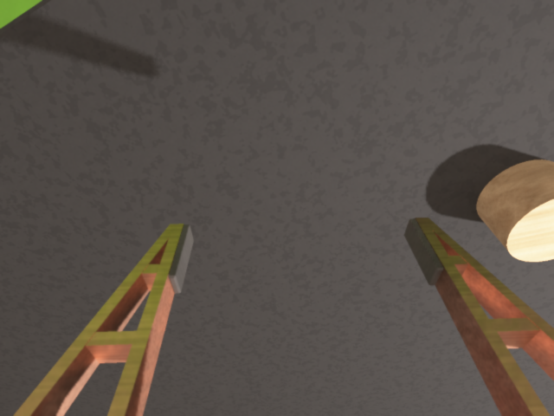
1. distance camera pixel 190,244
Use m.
It's 0.102 m away.
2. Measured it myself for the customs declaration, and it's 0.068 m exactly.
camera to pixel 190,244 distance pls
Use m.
0.068 m from the camera.
